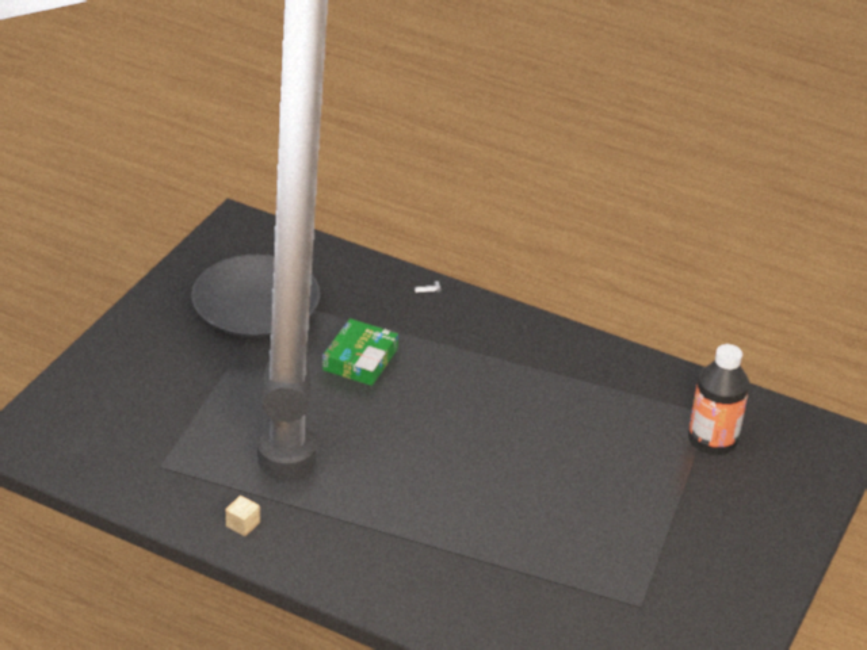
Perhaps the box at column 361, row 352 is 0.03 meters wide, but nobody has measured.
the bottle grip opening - 0.06 meters
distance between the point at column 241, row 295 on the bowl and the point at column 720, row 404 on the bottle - 0.68 meters
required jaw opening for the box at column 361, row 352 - 0.08 meters
